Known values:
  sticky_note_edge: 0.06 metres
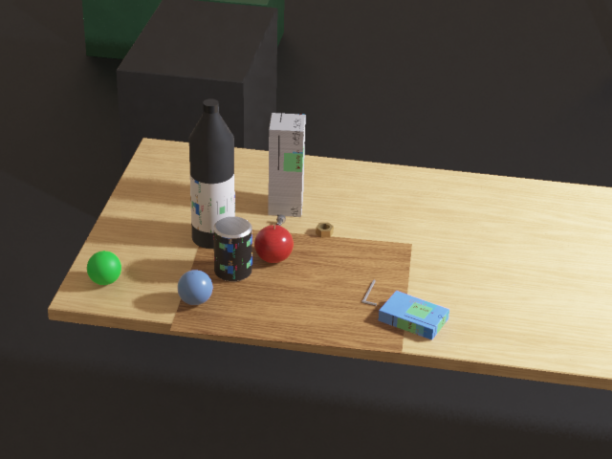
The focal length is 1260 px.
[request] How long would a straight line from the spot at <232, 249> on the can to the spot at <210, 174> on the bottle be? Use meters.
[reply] About 0.16 metres.
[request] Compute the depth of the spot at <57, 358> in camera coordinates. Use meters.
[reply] About 3.67 metres.
